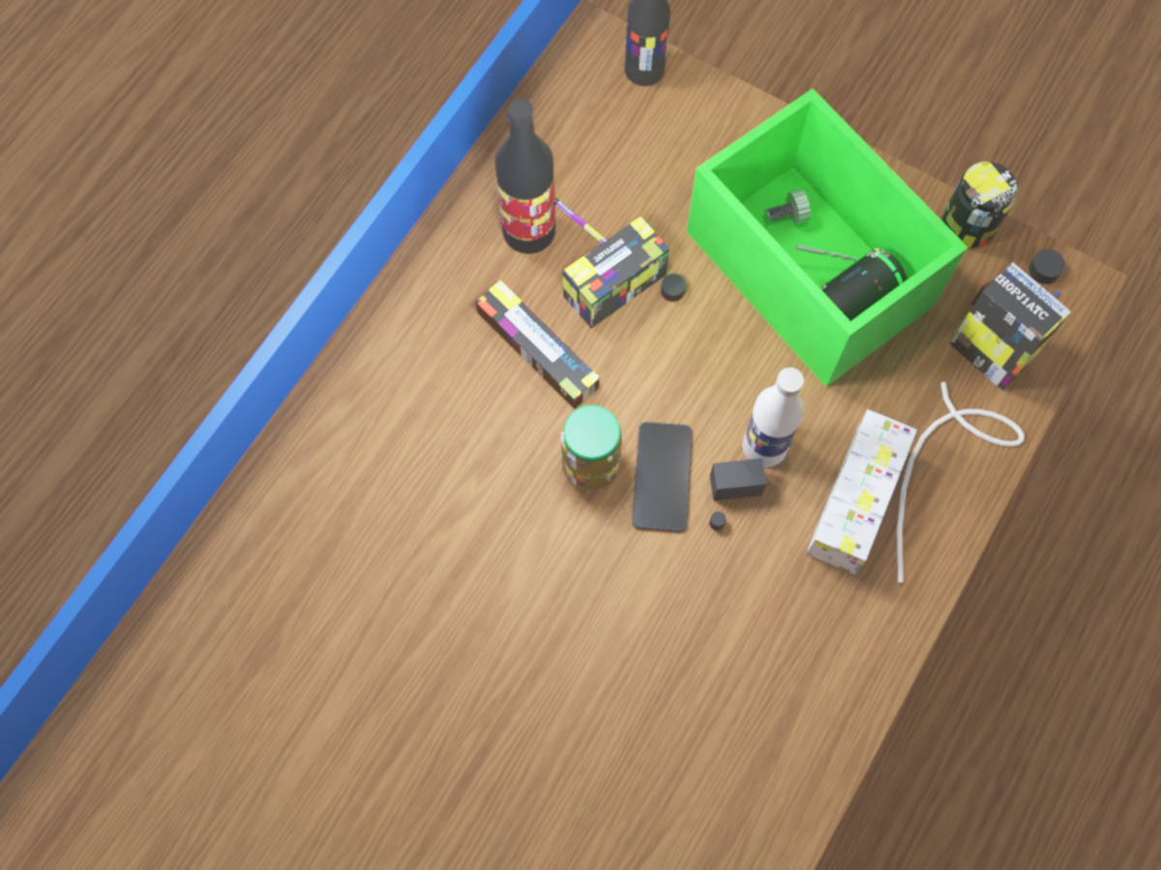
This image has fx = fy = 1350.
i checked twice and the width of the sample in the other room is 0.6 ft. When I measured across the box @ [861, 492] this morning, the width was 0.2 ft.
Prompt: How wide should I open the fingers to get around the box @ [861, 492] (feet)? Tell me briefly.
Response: From what you told me, 0.2 ft.

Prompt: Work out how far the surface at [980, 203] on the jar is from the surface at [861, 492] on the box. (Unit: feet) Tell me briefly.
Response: I get 1.3 ft.

